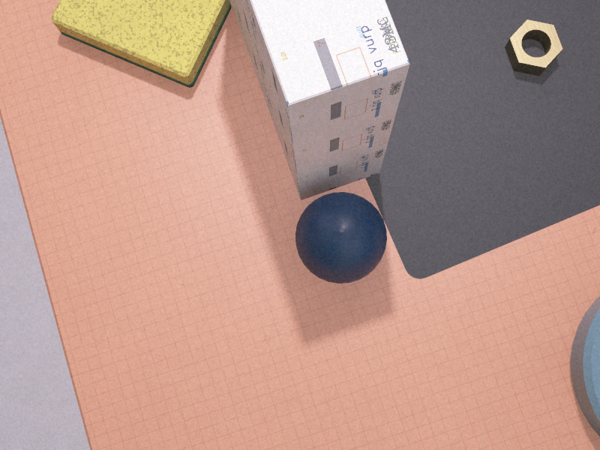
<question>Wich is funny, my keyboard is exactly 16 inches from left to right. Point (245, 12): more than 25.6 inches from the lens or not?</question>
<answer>nope</answer>
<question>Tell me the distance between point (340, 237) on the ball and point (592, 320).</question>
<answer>6.7 inches</answer>
